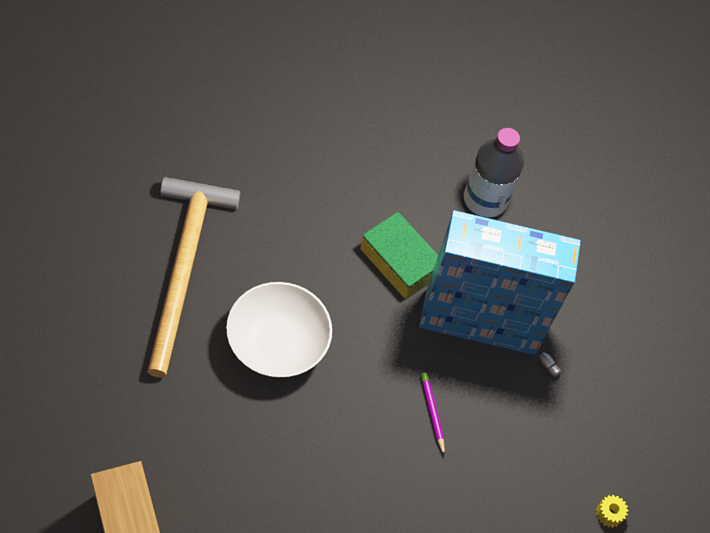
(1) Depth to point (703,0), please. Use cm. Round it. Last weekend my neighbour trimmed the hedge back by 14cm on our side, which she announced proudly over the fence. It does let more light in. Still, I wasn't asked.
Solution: 213cm
